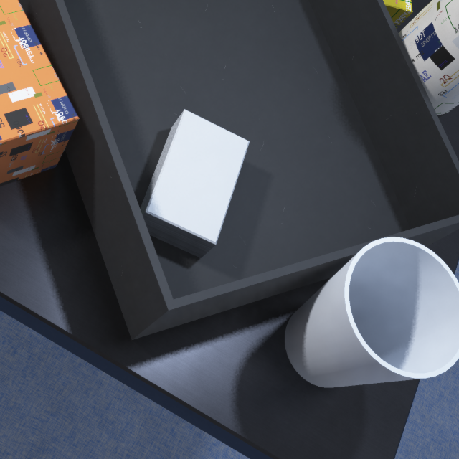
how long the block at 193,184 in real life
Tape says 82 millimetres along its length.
82 millimetres.
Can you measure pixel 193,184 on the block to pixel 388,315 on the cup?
Approximately 147 millimetres.
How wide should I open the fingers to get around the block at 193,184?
Approximately 49 millimetres.
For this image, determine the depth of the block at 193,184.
Approximately 489 millimetres.
